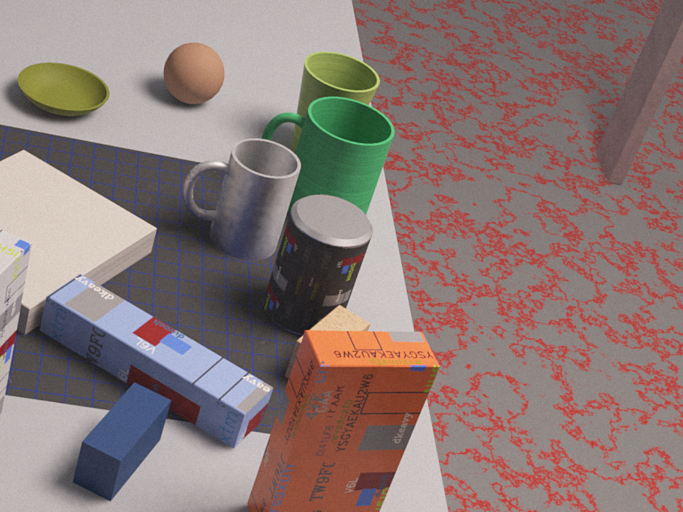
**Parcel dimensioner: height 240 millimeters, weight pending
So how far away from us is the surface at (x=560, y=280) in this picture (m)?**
The surface at (x=560, y=280) sits about 2.857 metres away.

